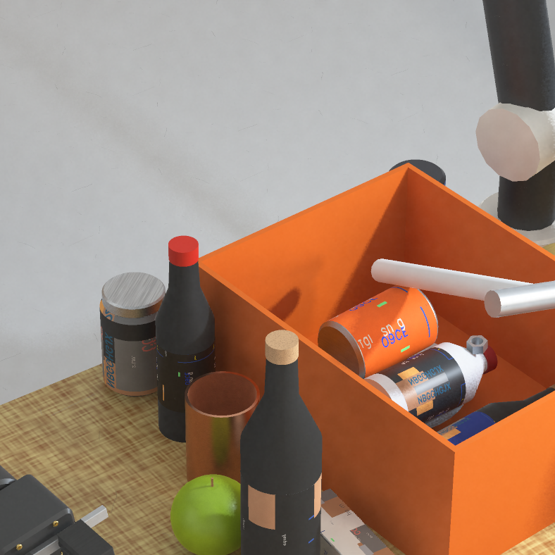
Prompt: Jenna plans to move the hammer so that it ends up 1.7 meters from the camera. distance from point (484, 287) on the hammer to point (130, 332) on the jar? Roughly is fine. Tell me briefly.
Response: ~0.4 meters

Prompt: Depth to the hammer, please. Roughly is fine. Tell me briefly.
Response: I'd say 2.4 meters.

